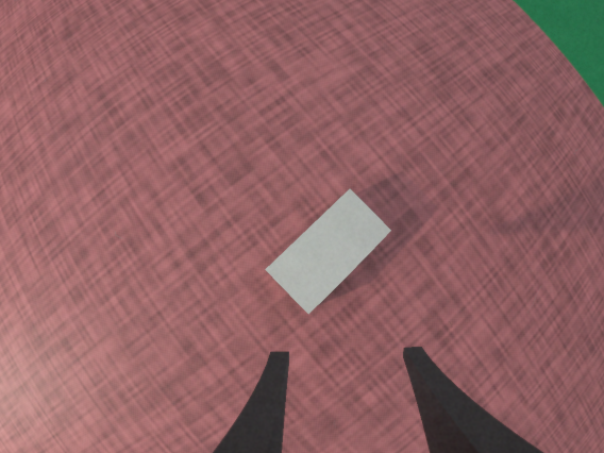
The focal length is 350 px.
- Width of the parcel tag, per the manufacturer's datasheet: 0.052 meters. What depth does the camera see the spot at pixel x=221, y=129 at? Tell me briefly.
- Roughly 0.217 meters from the viewpoint.
